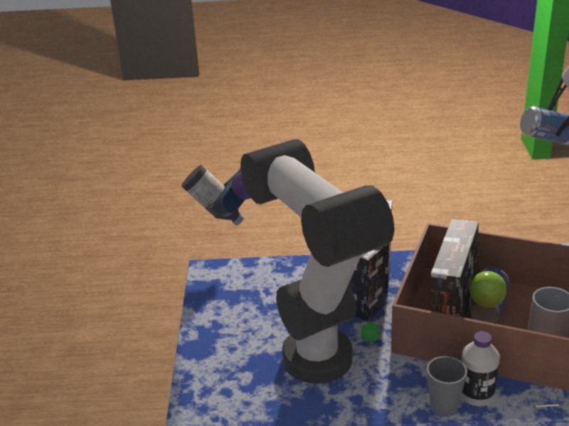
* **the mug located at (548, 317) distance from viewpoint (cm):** 157
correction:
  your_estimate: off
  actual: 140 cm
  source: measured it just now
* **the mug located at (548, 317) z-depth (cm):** 140
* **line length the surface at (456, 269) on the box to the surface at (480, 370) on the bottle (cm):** 19
